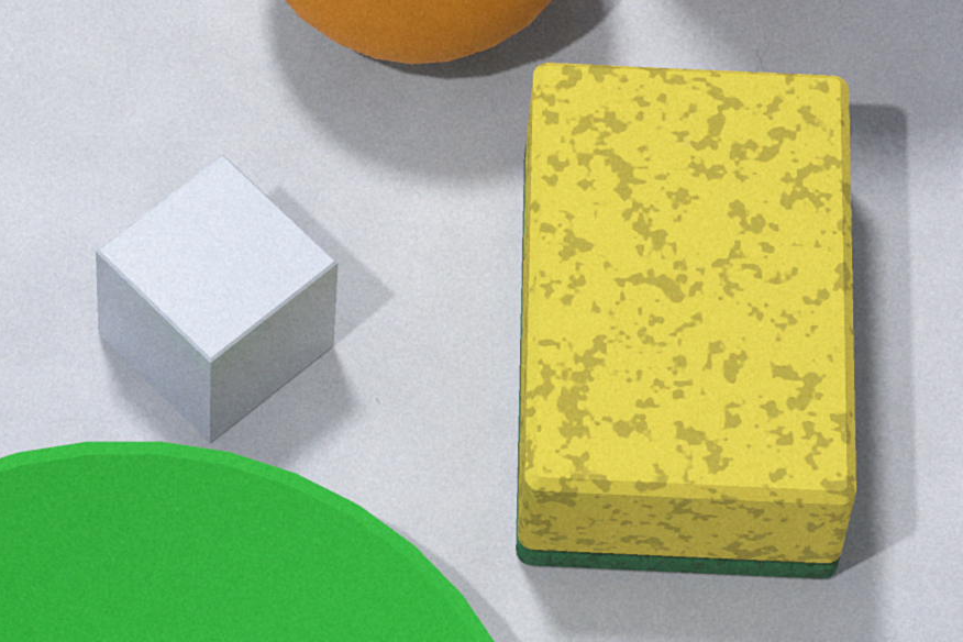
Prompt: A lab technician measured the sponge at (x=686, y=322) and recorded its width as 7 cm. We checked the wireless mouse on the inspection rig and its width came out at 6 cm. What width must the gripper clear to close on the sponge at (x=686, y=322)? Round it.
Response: Width-wise, the sponge at (x=686, y=322) comes in at 7 cm.

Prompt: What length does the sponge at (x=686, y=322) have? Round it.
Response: The longest visible dimension of the sponge at (x=686, y=322) is 11 cm.

